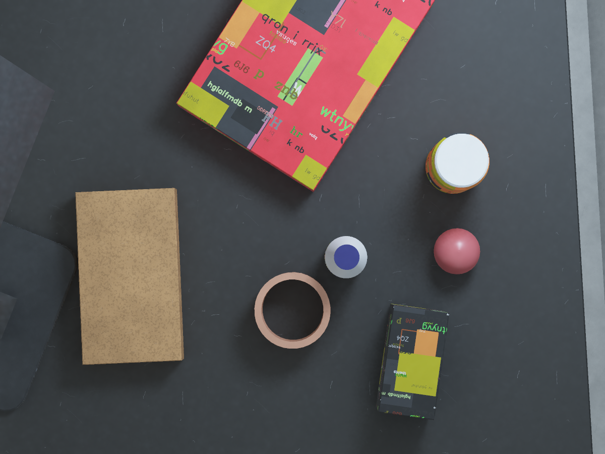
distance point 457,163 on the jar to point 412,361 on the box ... 0.25m
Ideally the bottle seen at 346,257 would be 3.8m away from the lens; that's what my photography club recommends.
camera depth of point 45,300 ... 2.01m
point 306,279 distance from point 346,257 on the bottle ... 0.09m
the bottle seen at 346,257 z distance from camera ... 1.89m
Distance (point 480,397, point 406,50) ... 0.44m
